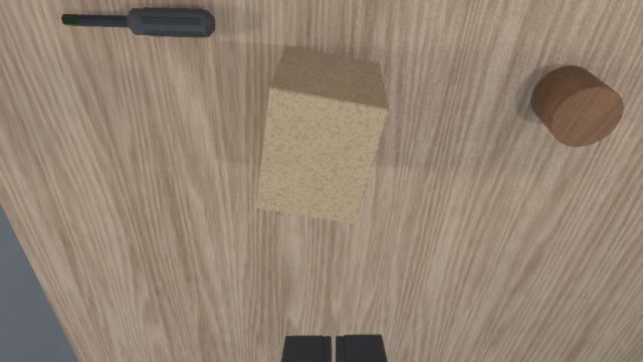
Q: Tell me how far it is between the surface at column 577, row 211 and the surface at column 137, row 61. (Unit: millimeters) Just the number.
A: 316
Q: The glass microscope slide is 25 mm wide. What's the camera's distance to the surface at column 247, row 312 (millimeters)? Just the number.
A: 386
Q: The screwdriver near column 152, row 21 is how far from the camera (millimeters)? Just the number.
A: 226
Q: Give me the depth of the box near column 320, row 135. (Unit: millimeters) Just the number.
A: 205
